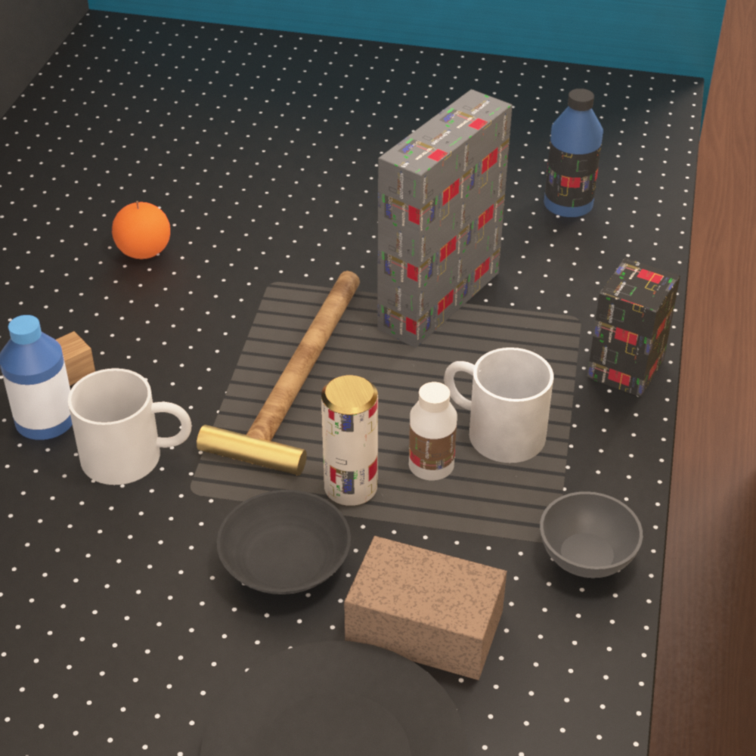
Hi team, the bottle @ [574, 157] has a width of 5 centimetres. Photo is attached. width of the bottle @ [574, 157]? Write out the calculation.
Actual span: about 5.0 cm (your figure)
So the width is 5.0 cm.
